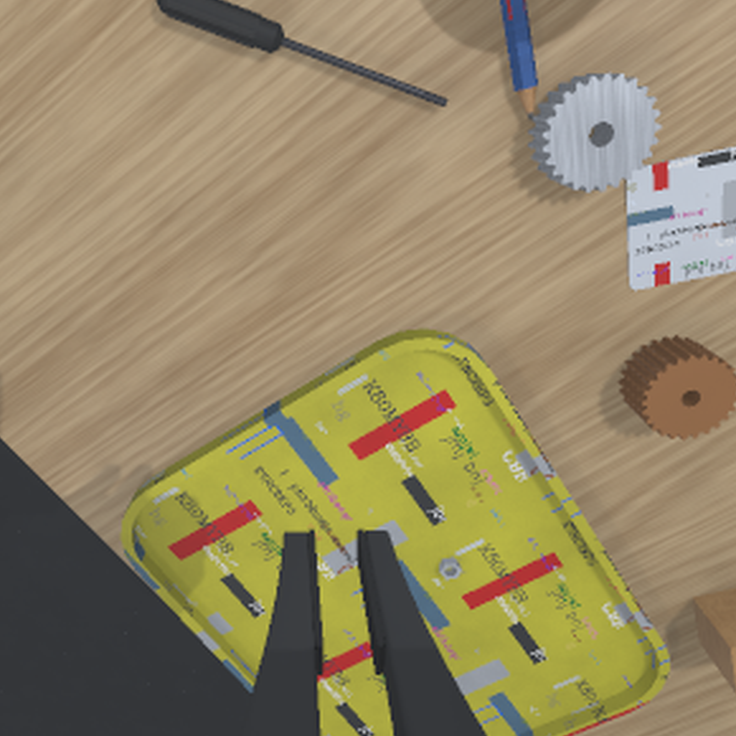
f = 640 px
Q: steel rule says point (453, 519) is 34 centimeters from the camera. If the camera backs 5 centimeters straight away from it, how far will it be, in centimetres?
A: 39
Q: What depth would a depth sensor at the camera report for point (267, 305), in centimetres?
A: 28.5
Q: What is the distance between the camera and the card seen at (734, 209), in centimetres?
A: 28.8
